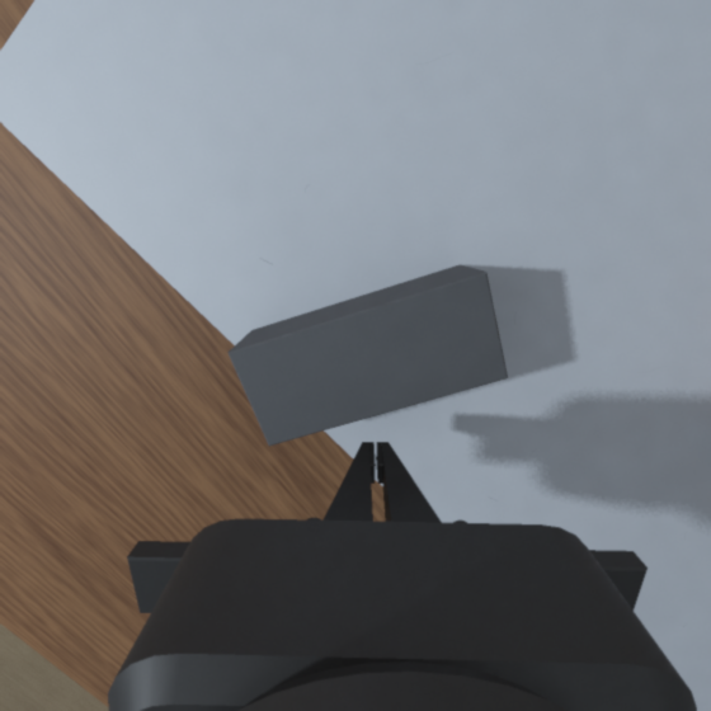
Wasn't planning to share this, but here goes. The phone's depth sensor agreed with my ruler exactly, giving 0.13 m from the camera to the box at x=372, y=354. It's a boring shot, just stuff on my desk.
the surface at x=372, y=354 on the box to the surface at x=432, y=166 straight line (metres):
0.08
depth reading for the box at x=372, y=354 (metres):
0.13
